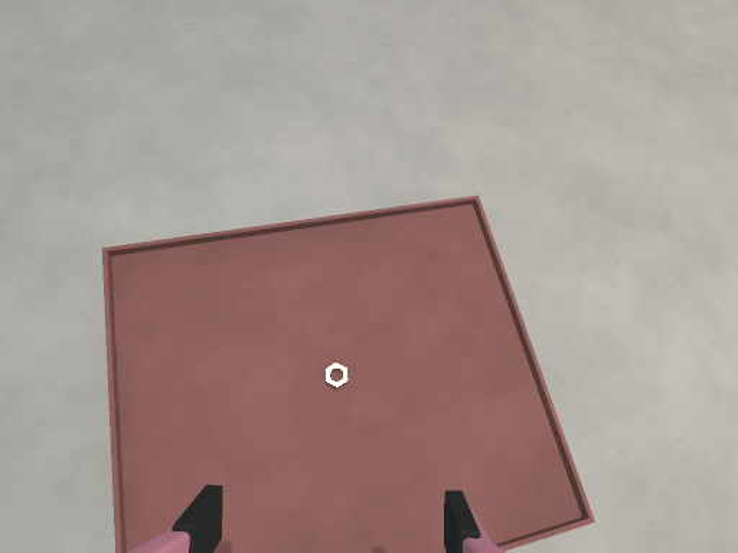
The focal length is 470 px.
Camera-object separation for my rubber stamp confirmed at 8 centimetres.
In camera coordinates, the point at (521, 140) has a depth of 38.2 centimetres.
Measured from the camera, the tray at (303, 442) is 27.1 centimetres away.
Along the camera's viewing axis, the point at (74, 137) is 32.7 centimetres out.
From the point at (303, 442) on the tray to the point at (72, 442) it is 12.6 centimetres.
